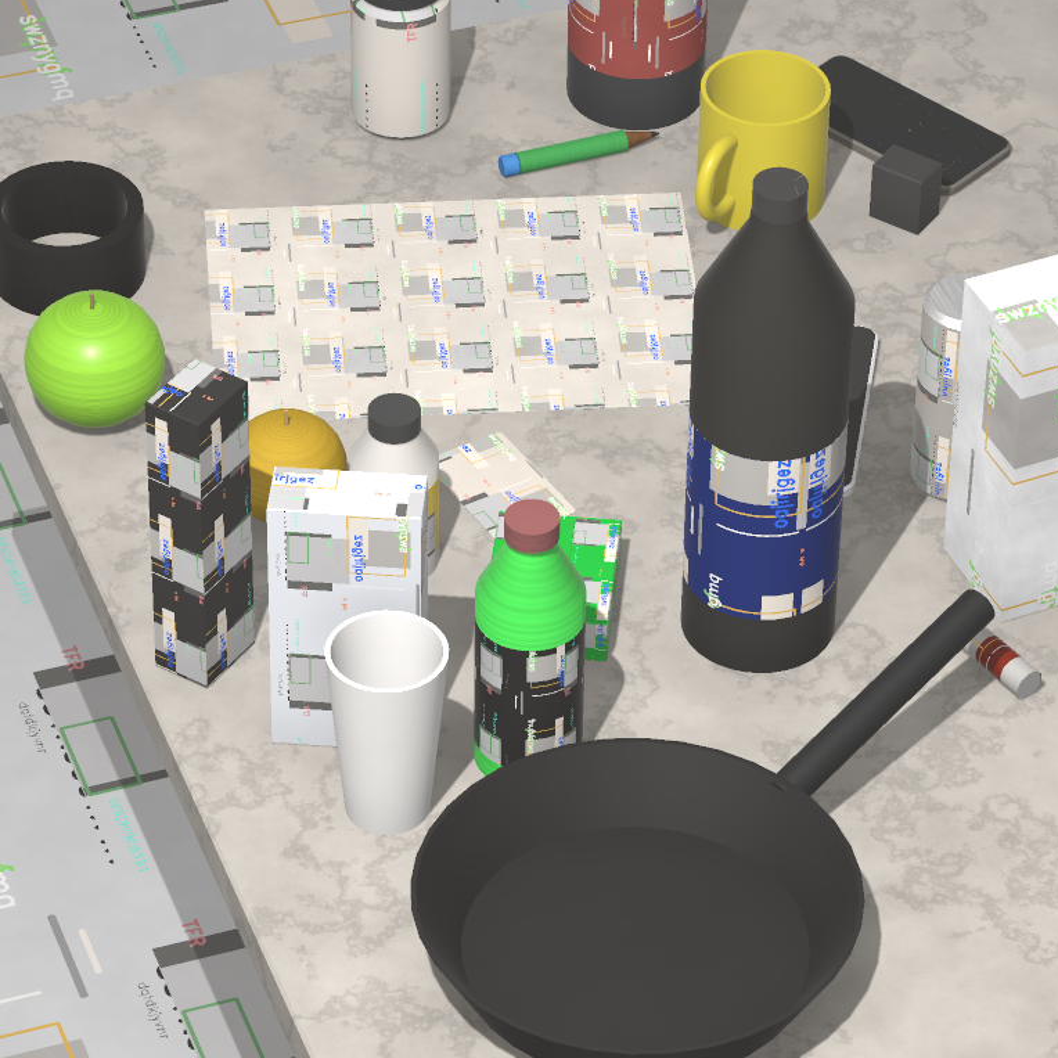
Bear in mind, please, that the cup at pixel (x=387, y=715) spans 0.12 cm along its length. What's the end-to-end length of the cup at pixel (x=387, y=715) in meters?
It looks closer to 0.12m, so I'd double-check that 0.12 cm.
